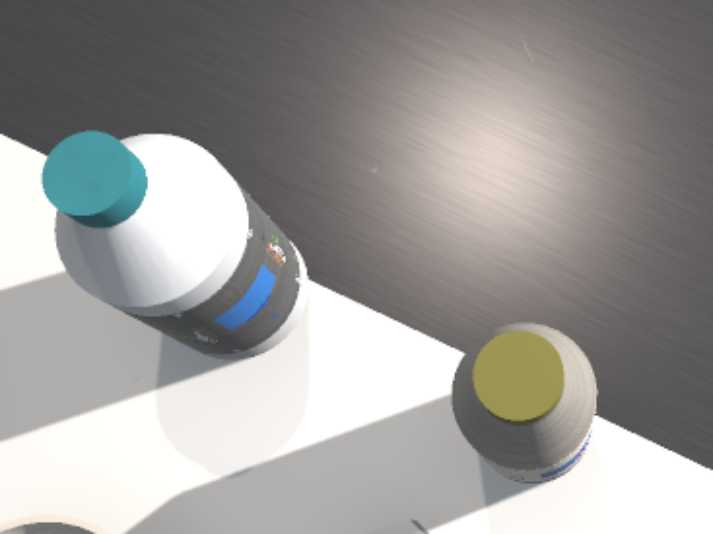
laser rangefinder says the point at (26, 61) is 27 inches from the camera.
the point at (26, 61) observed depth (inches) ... 27
